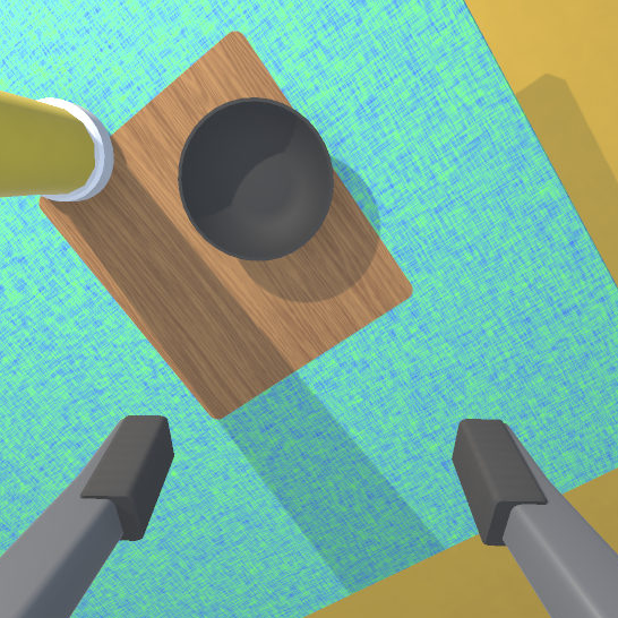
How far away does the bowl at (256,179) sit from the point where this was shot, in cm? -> about 40.2 cm
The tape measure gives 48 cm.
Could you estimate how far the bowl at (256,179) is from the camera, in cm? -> 48 cm
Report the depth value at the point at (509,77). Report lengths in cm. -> about 124.7 cm
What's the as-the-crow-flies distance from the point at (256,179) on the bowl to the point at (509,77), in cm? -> about 113.3 cm
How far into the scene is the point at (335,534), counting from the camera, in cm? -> about 60.2 cm
